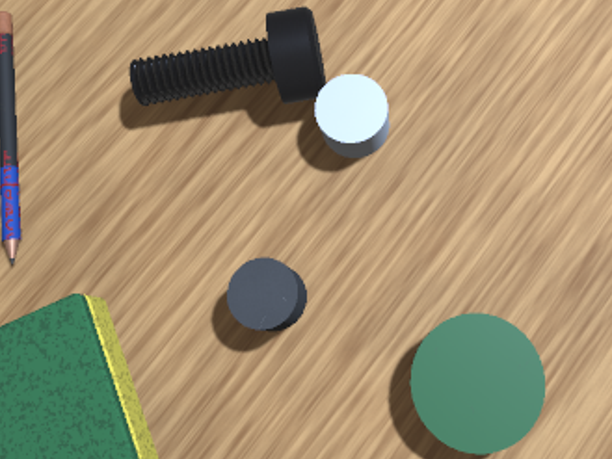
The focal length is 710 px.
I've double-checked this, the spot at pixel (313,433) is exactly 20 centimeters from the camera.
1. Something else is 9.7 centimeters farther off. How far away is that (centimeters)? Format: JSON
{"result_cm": 29.7}
